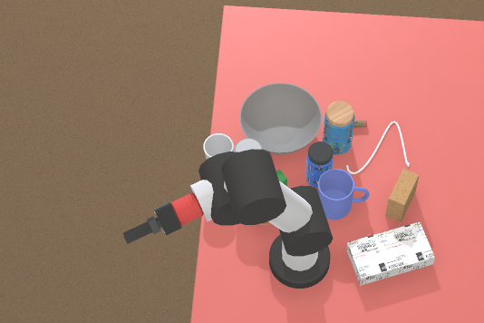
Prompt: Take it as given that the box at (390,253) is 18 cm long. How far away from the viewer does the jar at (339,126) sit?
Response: 294 cm

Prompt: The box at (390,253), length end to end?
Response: 18 cm

